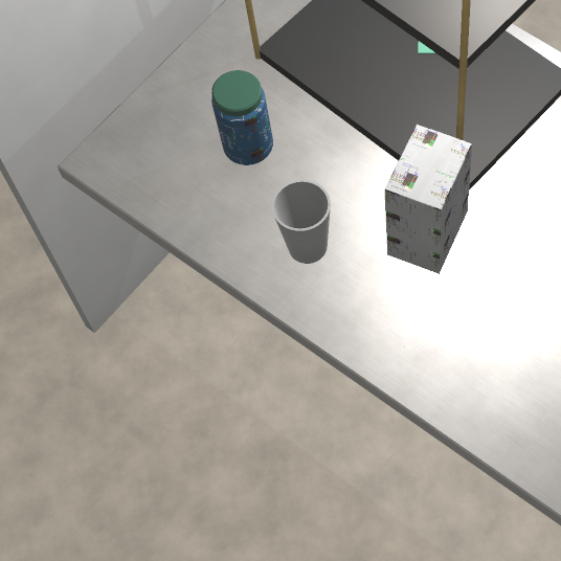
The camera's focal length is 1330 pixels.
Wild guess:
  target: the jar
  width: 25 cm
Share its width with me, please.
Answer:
6 cm or so.
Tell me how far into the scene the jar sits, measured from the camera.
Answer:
The depth is 157 cm.
